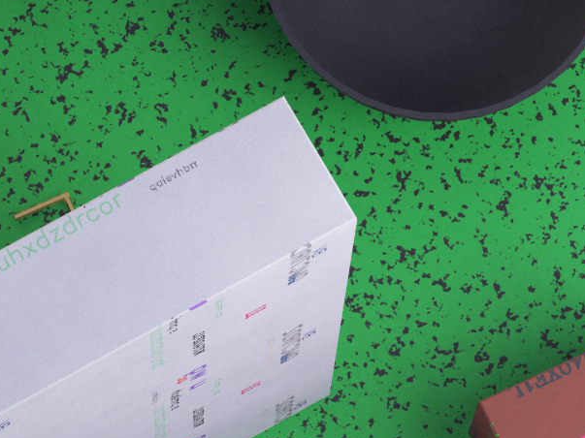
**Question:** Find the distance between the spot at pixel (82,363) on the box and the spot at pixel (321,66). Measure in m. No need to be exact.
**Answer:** Approximately 0.3 m.

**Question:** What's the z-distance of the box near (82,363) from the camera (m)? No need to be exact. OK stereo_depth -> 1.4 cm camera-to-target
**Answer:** 1.4 cm can't be right. It looks like about 1.4 m.

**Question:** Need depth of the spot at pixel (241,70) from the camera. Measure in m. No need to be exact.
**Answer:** Approximately 1.7 m.

